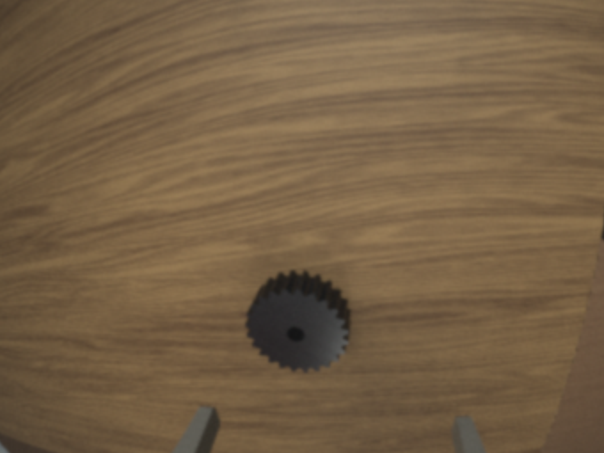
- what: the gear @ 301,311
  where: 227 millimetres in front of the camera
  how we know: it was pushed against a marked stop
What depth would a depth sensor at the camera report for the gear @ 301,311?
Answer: It's 227 millimetres, as stated.
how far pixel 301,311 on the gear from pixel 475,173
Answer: 133 millimetres
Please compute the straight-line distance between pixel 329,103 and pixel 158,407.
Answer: I get 329 millimetres.
